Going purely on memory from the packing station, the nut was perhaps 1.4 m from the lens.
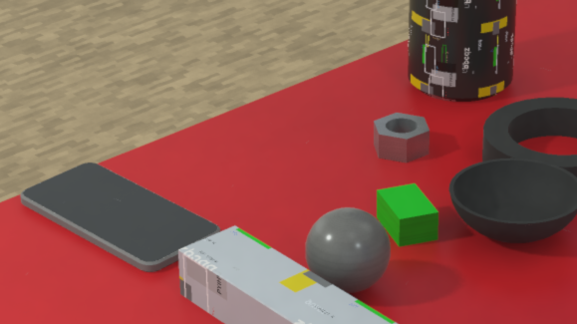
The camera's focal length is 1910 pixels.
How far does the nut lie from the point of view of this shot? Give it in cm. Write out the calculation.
True size ≈ 4.1 cm
Endpoints: (374, 138), (429, 138)
Apparent size = 429 − 374 = 55 px
Distance from the camera = focal length × true size ÷ apparent size = 1910 × 4.1 ÷ 55 = 142.4 cm
